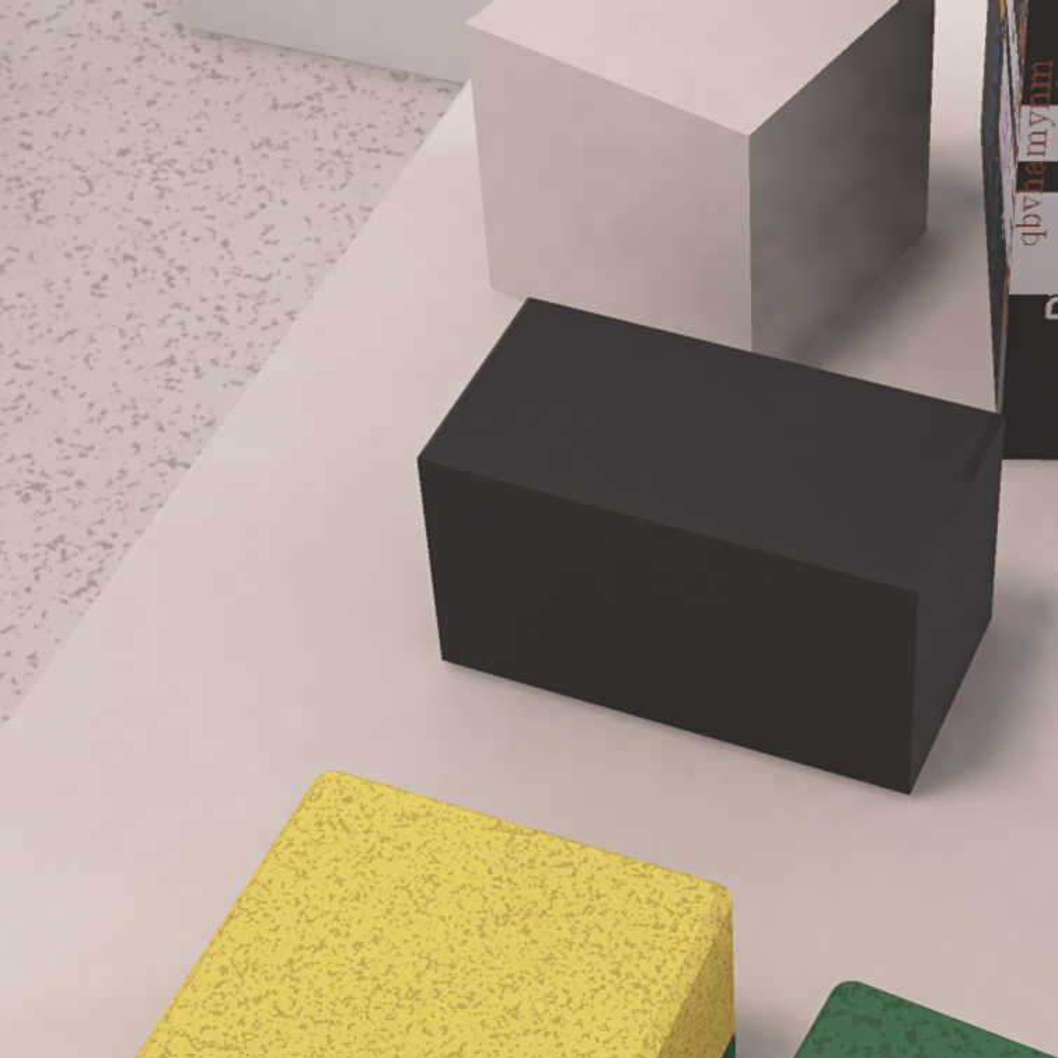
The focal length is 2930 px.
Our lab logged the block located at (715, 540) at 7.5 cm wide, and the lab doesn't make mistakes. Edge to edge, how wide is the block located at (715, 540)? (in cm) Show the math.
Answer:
True size = 7.5 cm, as given
Answer: 7.5 cm
